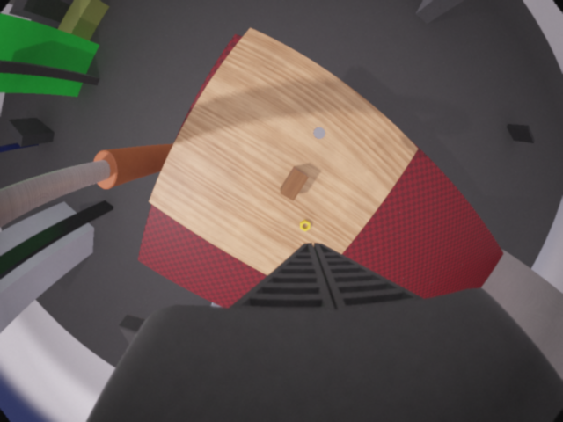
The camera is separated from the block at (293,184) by 35 centimetres.
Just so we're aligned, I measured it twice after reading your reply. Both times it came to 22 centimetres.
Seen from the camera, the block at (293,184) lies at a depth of 22 centimetres.
